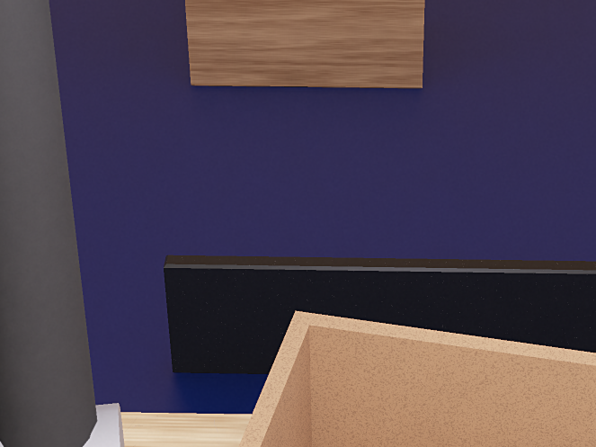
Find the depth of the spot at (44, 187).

72.1 centimetres

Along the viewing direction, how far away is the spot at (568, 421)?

102.3 centimetres

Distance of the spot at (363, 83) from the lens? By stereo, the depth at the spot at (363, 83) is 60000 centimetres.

Roughly 315.2 centimetres. The 60000 centimetres figure must have the wrong number or unit.

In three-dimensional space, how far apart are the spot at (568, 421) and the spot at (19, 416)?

40.3 centimetres

